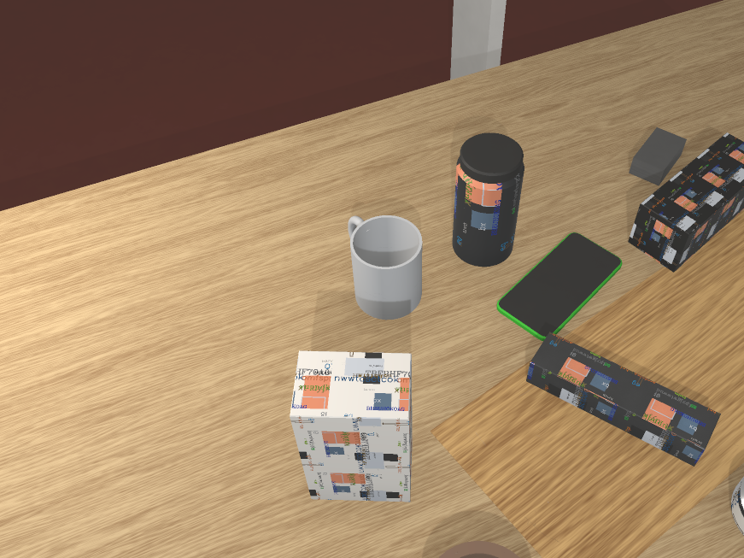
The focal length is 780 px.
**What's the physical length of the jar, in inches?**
6.2 inches

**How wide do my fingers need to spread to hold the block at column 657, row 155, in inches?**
1.9 inches

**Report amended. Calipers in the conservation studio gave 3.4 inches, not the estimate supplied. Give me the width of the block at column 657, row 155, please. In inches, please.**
3.4 inches

